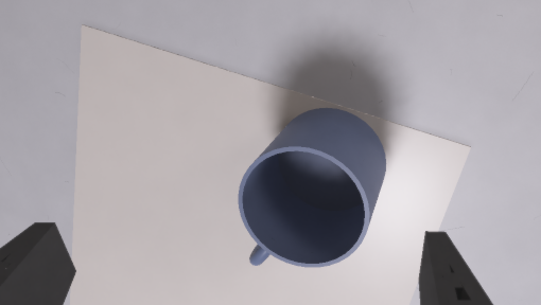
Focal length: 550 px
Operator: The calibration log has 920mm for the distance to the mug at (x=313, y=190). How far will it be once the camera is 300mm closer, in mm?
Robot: It works out to 620mm.
